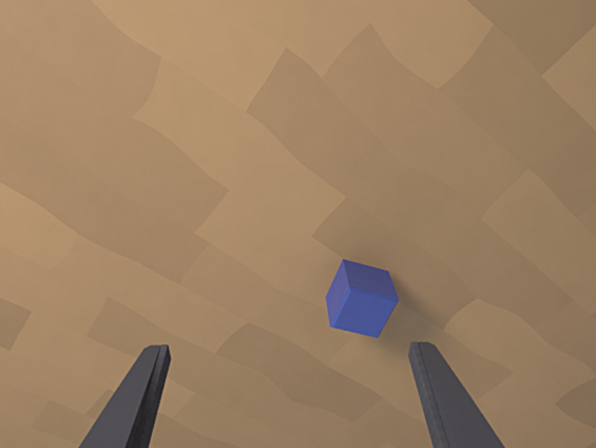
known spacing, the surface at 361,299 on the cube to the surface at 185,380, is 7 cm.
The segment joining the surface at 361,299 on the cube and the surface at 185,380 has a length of 7 cm.
